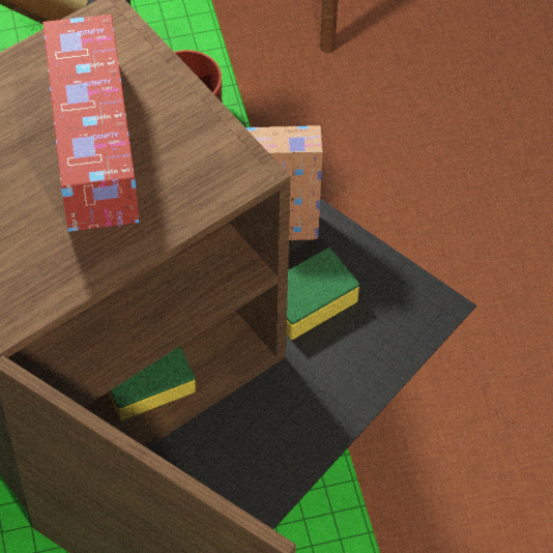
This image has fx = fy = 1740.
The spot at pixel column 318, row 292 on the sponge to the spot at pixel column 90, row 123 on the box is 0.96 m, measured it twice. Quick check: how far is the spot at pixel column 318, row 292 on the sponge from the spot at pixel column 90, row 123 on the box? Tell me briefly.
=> Using the given value, 0.96 m.
